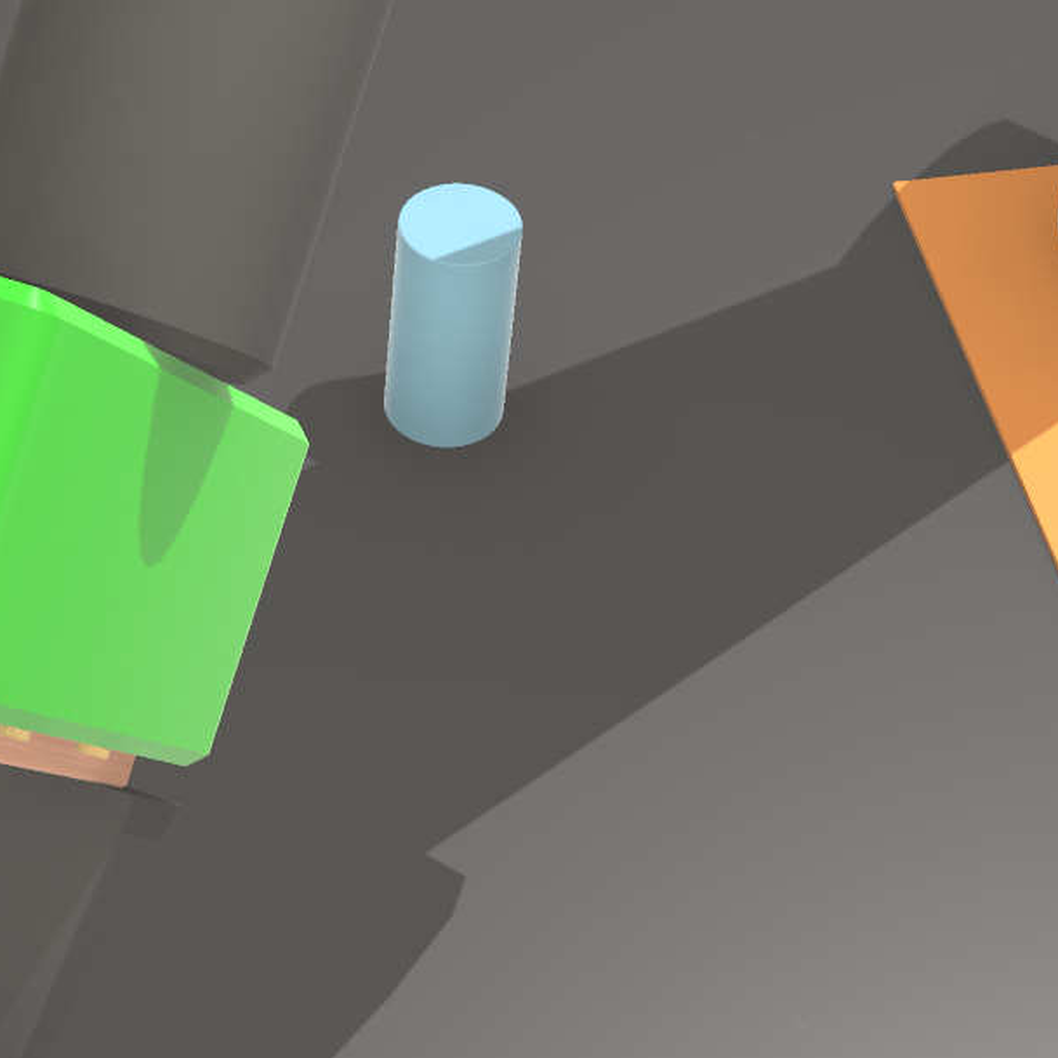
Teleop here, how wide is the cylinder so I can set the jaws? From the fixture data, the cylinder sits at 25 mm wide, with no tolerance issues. 25 mm.
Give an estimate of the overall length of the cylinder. 58 mm.
